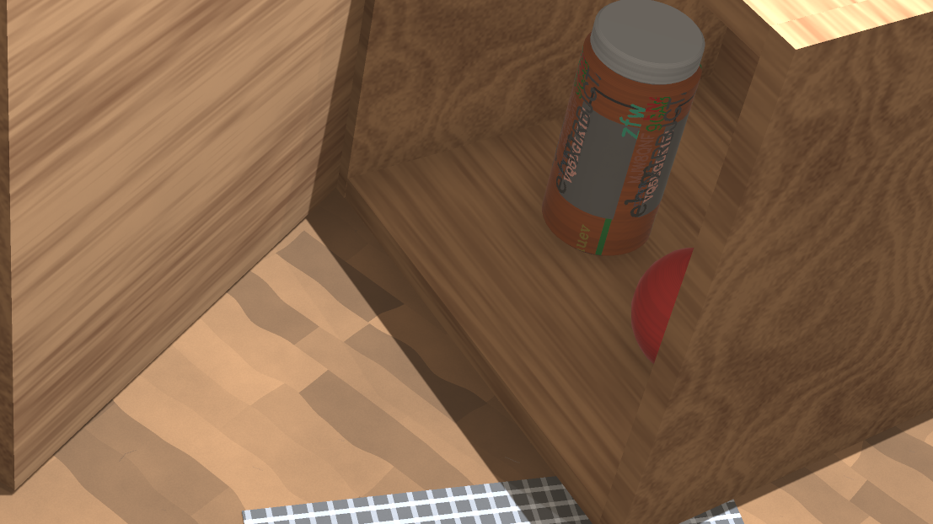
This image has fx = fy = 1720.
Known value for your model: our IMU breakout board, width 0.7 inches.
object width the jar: 2.6 inches
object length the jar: 6.2 inches
